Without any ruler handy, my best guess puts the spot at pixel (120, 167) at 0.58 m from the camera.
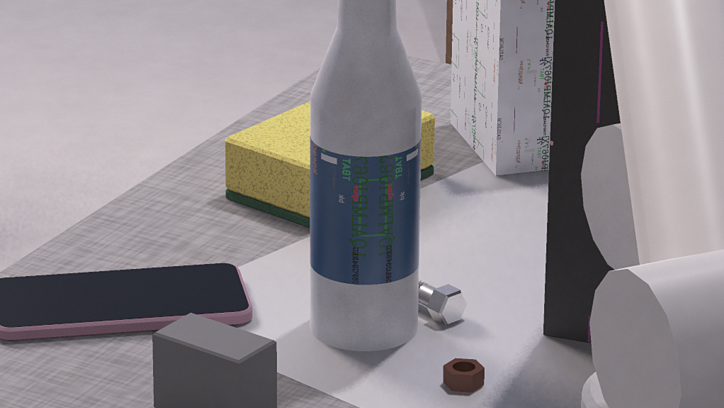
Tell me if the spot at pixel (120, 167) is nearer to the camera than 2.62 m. nope
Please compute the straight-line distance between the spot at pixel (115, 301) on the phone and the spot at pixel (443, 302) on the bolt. 0.18 m
